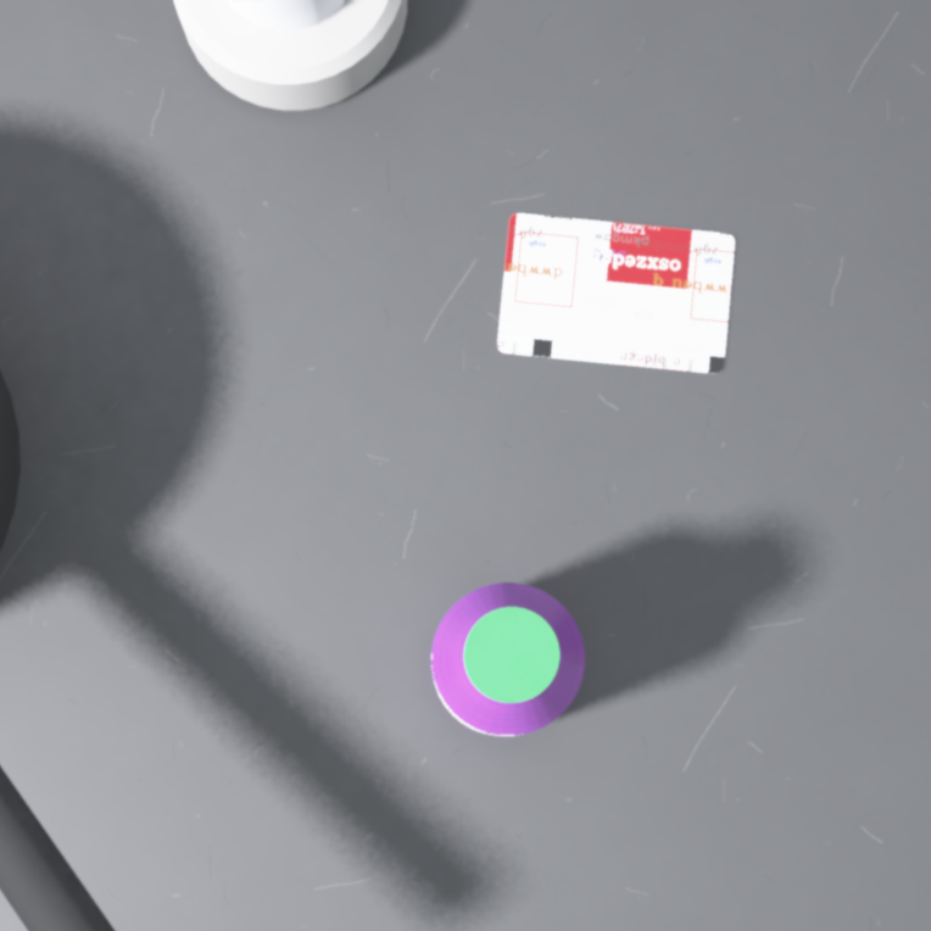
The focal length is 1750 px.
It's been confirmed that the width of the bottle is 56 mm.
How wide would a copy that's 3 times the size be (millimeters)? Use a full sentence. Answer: Going by the figure you gave, it's 168 mm.
